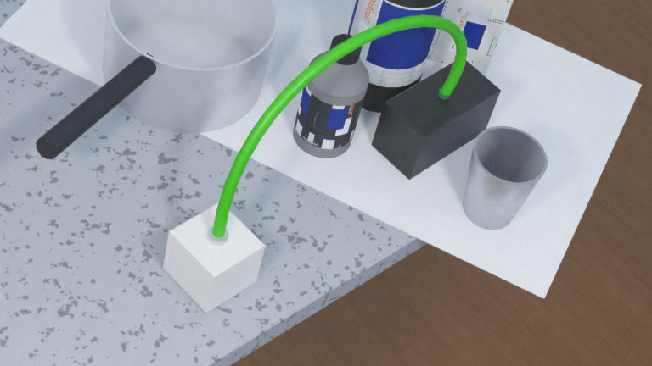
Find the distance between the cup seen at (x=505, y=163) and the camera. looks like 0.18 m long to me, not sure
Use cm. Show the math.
True span ≈ 10.3 cm
Opposite edges: (468, 217), (525, 132)
Span in pixels = √((525 - 468)² + (217 - 132)²) = 102 px
Focal length ≈ 1510 px
Distance from the camera = focal length · true span / span in pixels = 1510 · 10.3 / 102 = 152.5 cm
